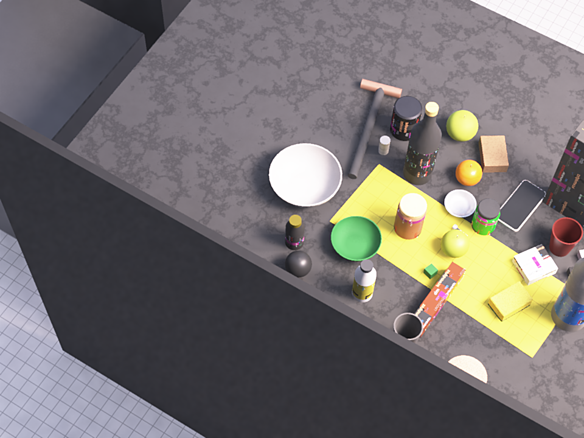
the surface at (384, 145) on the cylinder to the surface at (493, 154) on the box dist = 0.29 metres
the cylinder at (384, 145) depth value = 2.96 metres
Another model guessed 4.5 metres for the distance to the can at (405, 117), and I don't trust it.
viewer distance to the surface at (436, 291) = 2.76 metres
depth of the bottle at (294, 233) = 2.79 metres
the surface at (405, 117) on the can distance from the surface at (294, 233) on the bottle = 0.43 metres
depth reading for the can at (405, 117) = 2.93 metres
